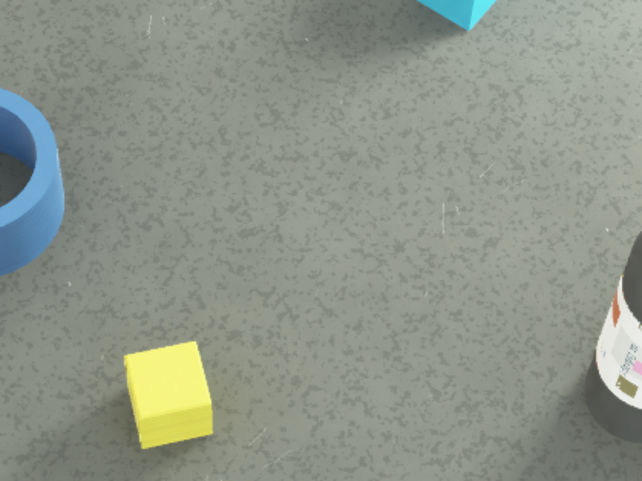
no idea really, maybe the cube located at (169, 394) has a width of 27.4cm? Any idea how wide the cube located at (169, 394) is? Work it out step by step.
Distance: about 93.7 cm
Opposite edges: (132, 402), (206, 386)
Span in pixels = sqrt((206 - 132)^2 + (402 - 386)^2) = 76 px
Focal length: about 1820 px
Real span = distance * span in pixels / focal length = 93.7 * 76 / 1820 = 3.9 cm
